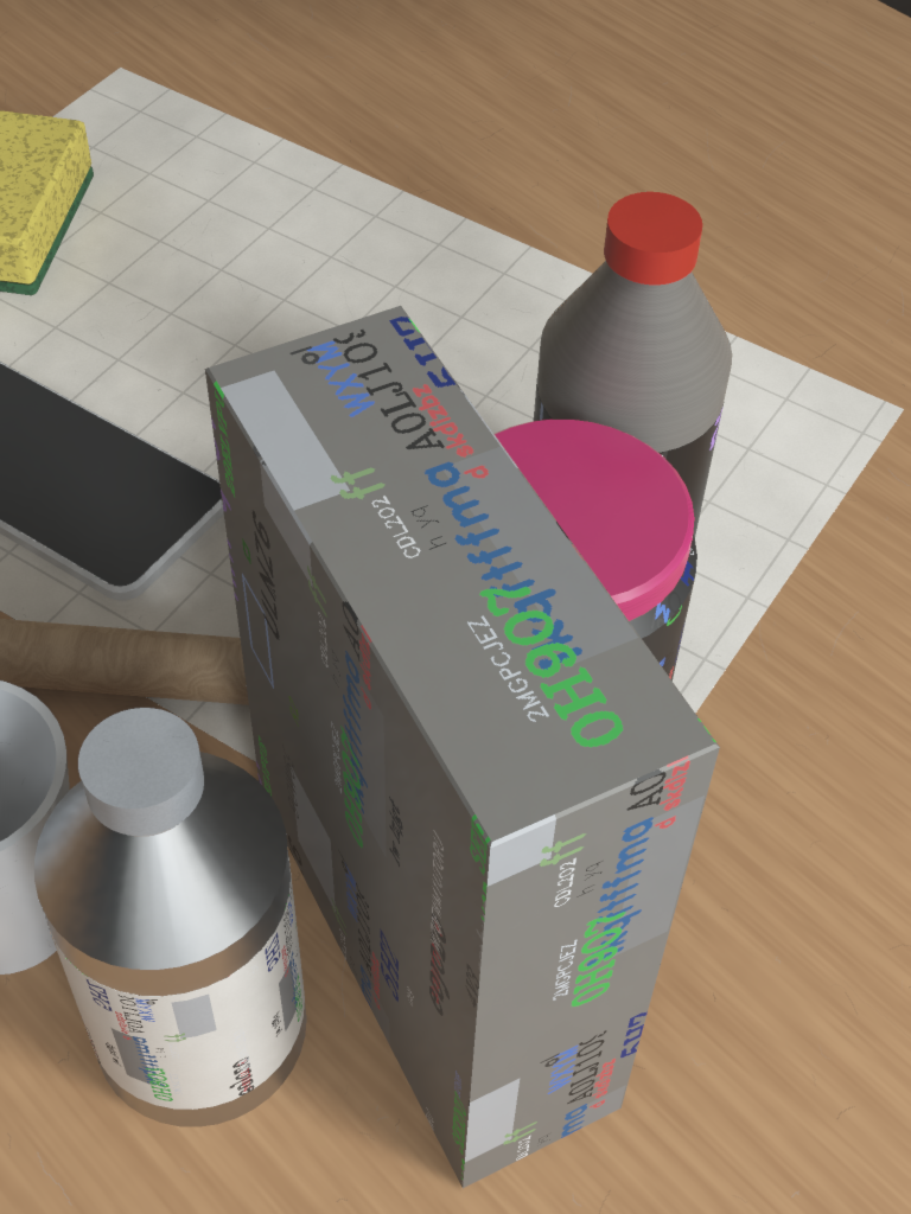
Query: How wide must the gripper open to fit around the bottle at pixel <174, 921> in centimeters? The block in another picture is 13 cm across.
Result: 6.6 centimeters
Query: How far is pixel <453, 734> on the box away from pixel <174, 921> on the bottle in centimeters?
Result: 11.3 centimeters
